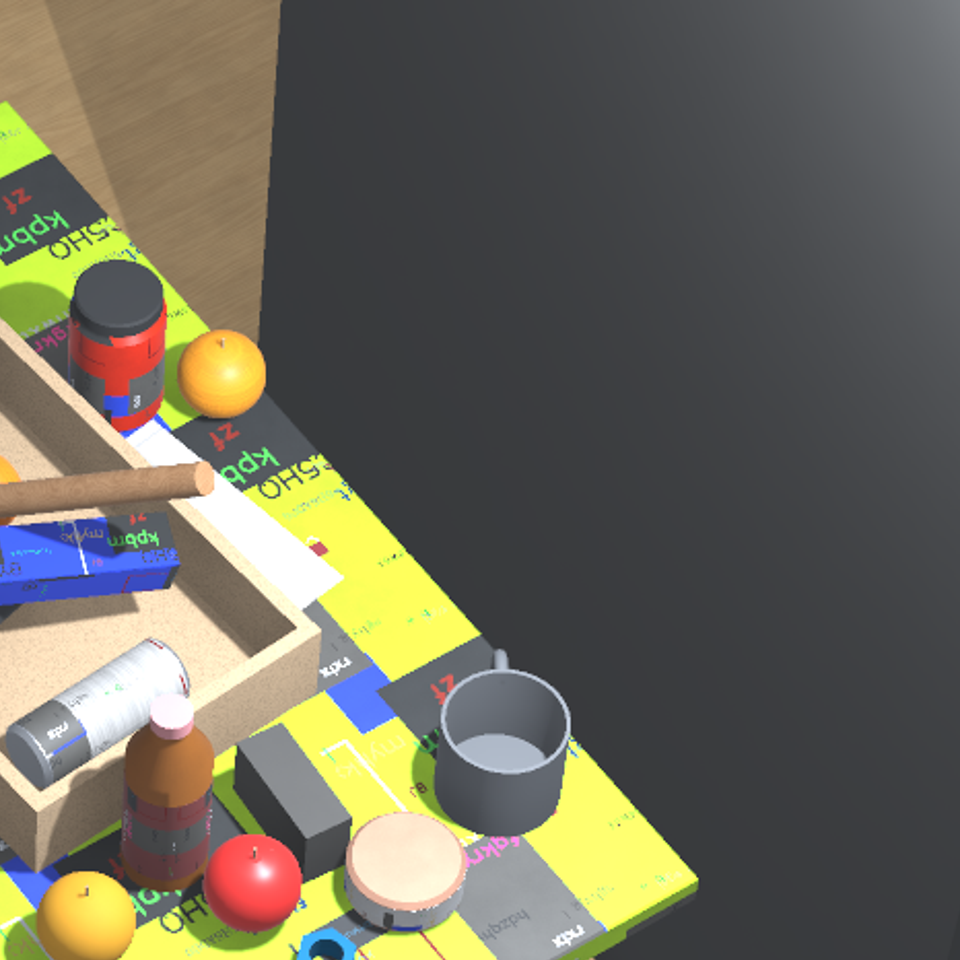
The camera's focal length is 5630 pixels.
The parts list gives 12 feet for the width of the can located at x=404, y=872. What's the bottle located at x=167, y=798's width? 0.2 feet.
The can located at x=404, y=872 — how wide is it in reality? I think there's been a mix-up: it looks like 0.3 feet, not 12 feet.
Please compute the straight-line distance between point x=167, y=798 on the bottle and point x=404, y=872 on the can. 0.6 feet.
